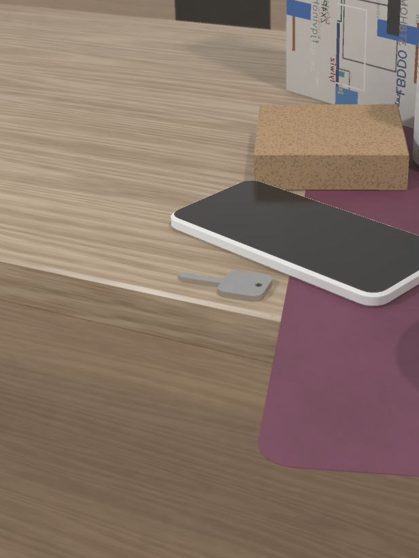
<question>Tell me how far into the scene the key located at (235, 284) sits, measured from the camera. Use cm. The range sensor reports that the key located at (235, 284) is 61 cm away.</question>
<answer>61 cm</answer>
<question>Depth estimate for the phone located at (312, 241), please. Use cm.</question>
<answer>64.3 cm</answer>
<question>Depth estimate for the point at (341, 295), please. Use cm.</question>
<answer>59.8 cm</answer>
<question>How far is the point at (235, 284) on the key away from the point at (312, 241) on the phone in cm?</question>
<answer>6.2 cm</answer>
